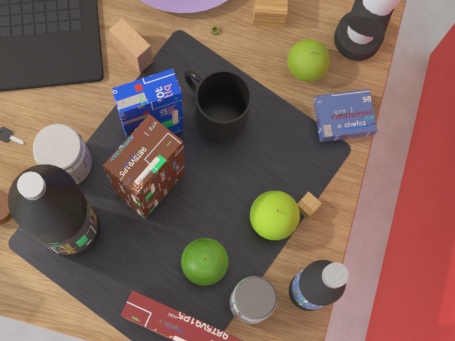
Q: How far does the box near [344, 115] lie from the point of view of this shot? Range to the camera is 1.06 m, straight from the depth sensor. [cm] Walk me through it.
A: Distance ≈ 106.0 cm (given)
No estimate is needed, so the answer is 106.0 cm.
